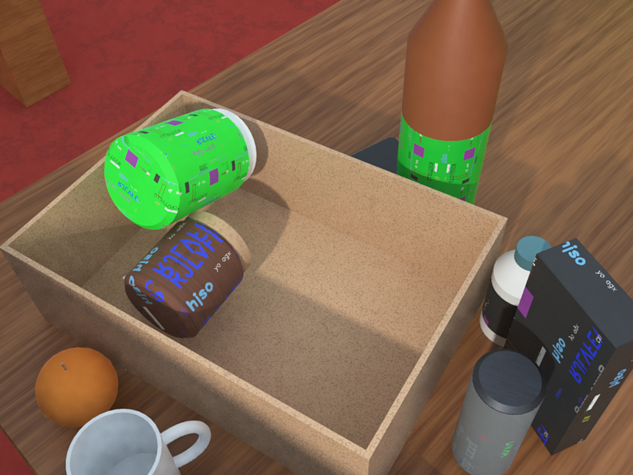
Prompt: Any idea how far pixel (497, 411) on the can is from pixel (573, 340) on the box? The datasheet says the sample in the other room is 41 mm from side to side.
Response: Around 78 mm, point to point.

